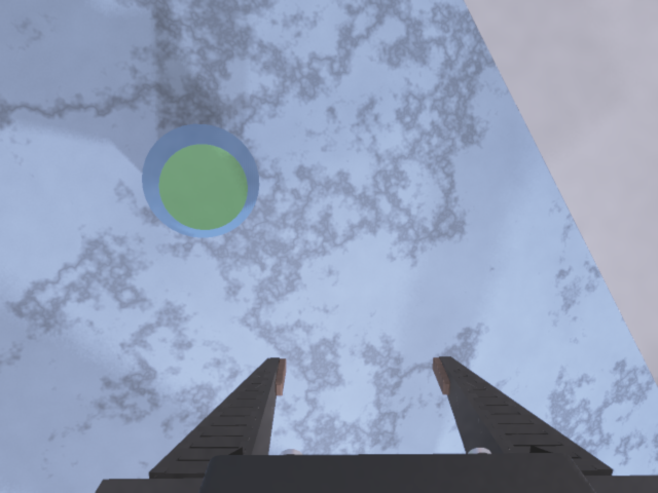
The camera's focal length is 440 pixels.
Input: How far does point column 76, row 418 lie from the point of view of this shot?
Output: About 28 centimeters from the camera.
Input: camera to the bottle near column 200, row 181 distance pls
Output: The camera is 15 centimeters from the bottle near column 200, row 181.
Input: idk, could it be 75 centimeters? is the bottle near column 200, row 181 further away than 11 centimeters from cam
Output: yes
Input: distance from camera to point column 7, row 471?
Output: I'd estimate 28 centimeters.
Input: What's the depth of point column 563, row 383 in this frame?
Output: Looks like 40 centimeters.
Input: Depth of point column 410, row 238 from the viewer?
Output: Roughly 32 centimeters from the viewpoint.
